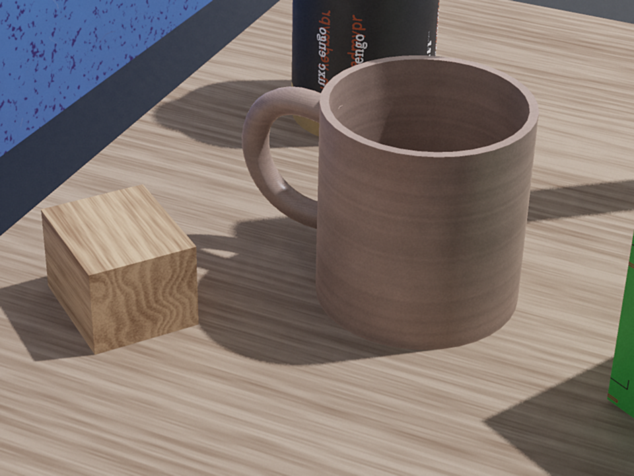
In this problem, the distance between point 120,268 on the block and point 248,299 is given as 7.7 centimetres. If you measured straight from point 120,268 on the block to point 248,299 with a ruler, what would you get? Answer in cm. 7.7 centimetres
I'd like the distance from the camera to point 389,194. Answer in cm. 62.2 centimetres
